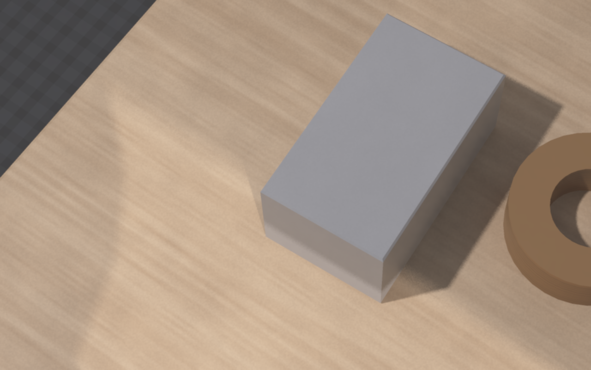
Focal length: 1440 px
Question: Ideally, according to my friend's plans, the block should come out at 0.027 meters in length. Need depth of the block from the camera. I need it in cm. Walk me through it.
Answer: Actual size ≈ 9.6 cm
Endpoints: (310, 262), (450, 46)
Size in the image = sqrt((450 - 310)^2 + (262 - 46)^2) = 257 px
Distance = focal length * actual size / size in the image = 1440 * 9.6 / 257 = 53.8 cm
